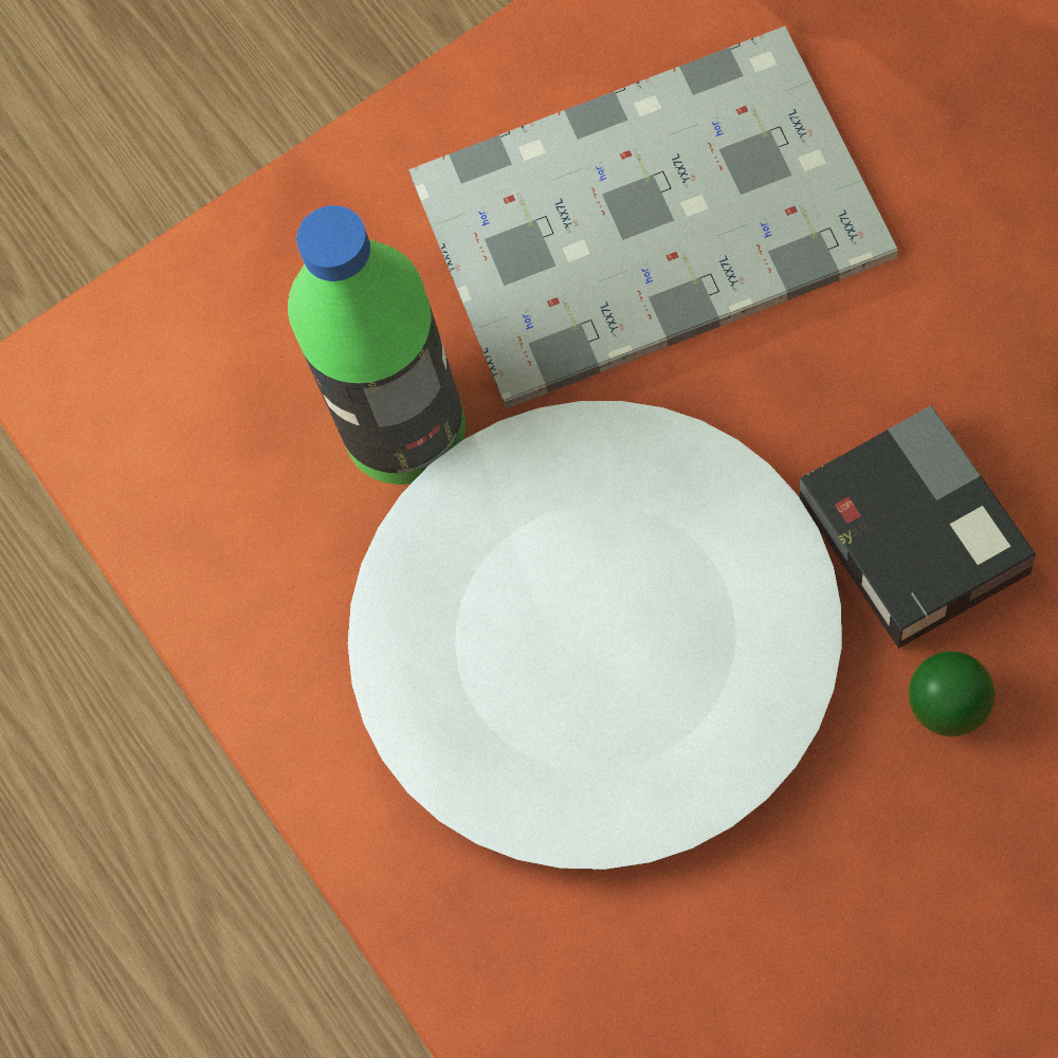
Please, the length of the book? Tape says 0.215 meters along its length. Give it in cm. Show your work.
Real span = 21.5 cm (given)
No estimate is needed, so the answer is 21.5 cm.
